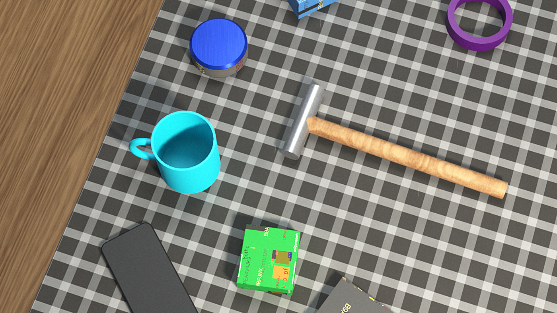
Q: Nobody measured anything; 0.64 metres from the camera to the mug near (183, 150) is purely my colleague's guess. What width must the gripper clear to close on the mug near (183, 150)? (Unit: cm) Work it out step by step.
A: Distance from the camera ~ 132.4 cm
Edge pixels: (157, 124), (216, 178)
Apparent span = sqrt((216 - 157)**2 + (178 - 124)**2) = 80 px
Focal length ~ 970 px
Physical span = distance from the camera * apparent span / focal length = 132.4 * 80 / 970 = 10.9 cm
